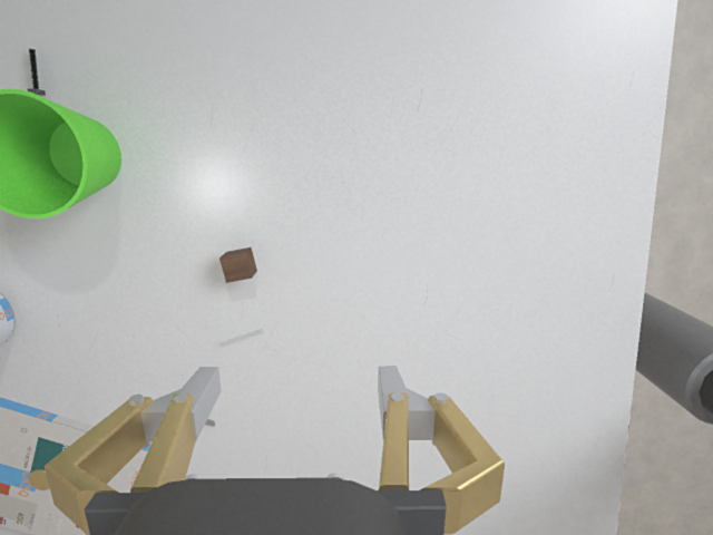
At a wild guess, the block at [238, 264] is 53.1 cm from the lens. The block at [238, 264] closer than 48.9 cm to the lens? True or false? true
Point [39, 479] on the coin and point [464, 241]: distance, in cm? 50.6 cm
